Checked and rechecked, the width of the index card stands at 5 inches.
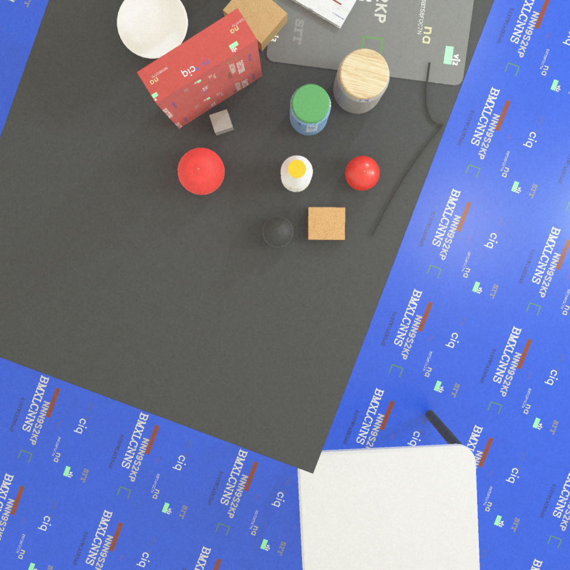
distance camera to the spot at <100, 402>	95 inches.
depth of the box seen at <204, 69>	47 inches.
